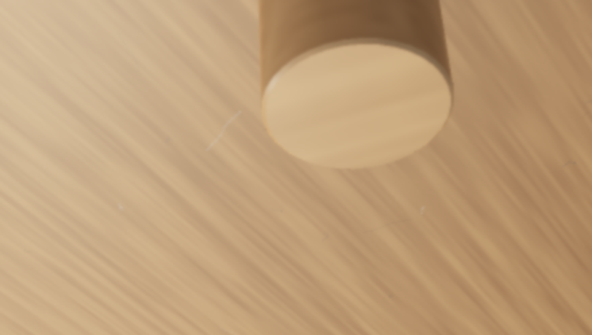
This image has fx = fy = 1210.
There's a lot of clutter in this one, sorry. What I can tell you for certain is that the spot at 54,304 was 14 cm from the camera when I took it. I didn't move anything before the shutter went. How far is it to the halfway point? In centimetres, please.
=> It works out to 7 cm.
